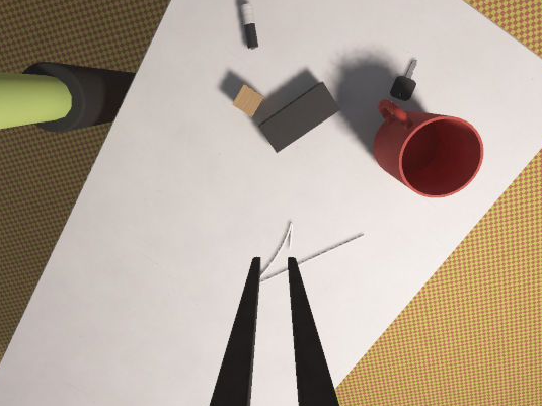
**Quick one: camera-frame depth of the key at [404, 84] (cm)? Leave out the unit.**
44.1

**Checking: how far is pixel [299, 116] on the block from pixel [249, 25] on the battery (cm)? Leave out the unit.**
12.7

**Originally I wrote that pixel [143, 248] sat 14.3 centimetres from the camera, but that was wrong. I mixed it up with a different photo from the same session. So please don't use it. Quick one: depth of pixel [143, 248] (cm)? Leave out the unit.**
52.3

